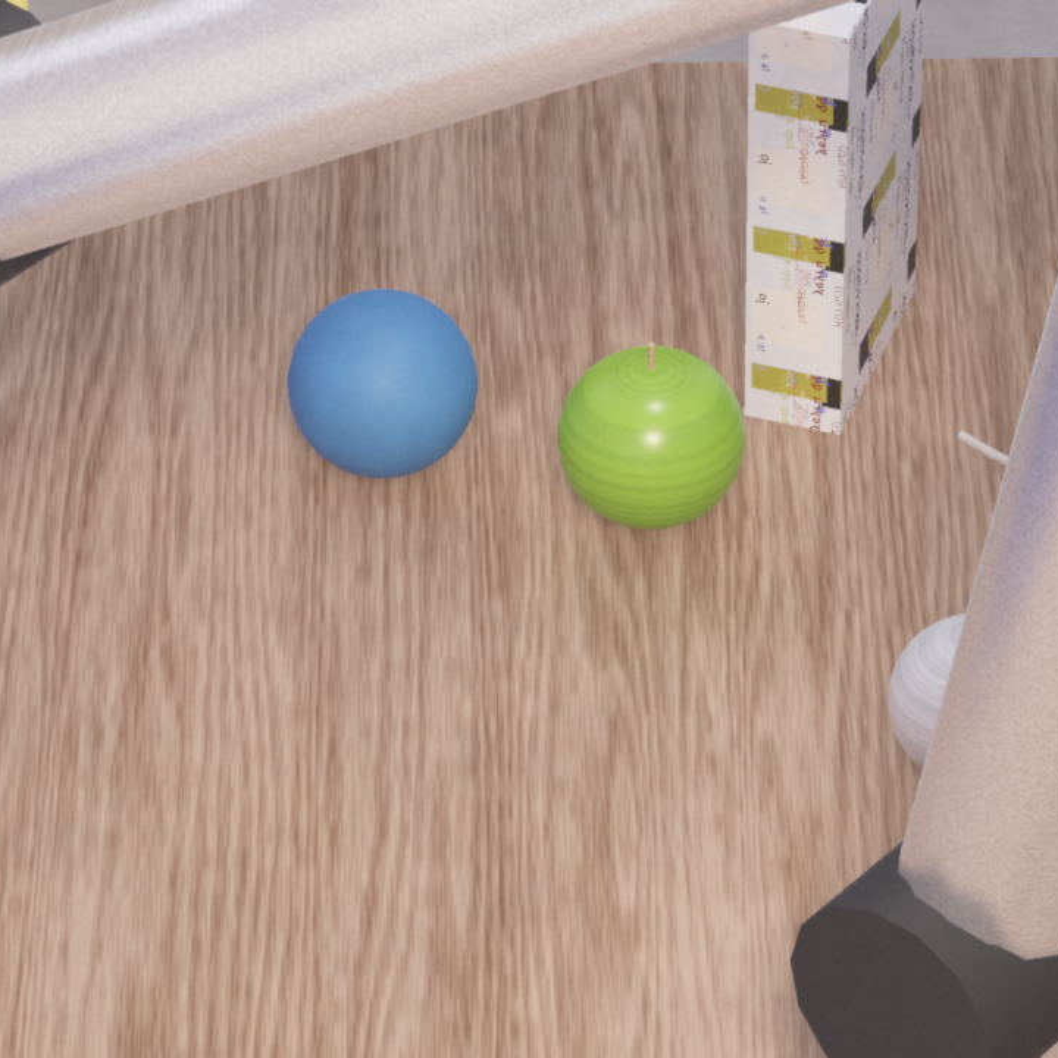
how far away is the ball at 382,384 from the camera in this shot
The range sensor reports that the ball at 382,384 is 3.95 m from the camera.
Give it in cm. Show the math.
Distance from the camera ≈ 395.0 cm (as stated)
Answer: 395.0 cm
